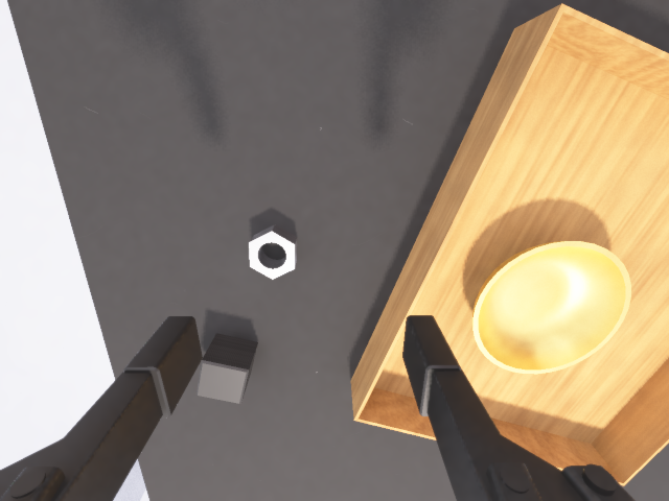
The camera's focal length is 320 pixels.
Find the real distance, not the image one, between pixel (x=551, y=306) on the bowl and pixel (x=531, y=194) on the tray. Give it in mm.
76 mm.
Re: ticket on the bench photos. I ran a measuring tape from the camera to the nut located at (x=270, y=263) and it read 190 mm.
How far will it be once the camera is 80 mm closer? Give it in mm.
110 mm.
